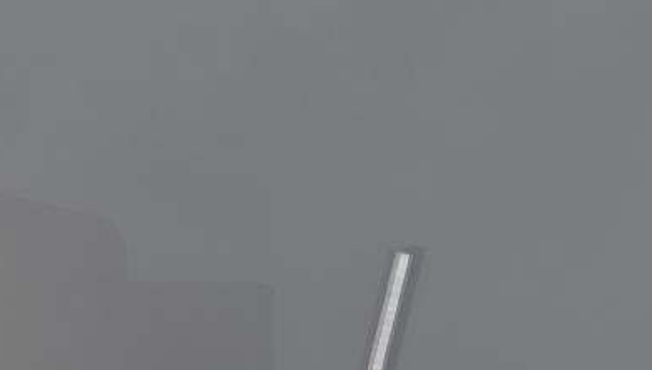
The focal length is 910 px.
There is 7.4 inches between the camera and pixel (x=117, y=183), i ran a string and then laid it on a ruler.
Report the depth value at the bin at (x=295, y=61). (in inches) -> 7.3
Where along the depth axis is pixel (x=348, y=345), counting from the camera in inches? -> 7.5
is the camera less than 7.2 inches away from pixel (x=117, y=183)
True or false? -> False.
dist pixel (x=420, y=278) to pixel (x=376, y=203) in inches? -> 0.7
